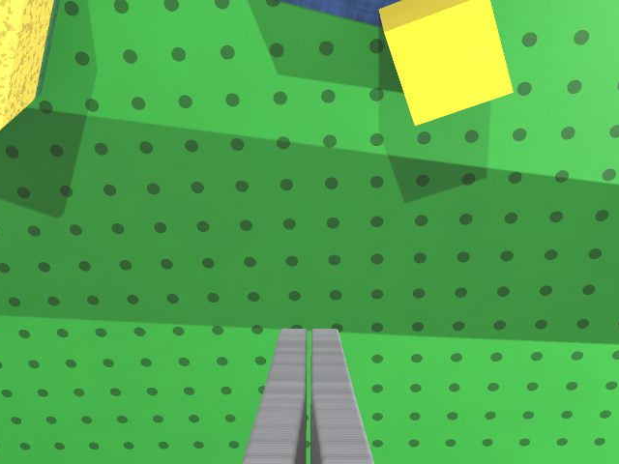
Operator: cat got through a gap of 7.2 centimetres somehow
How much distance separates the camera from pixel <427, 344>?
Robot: 32.1 centimetres
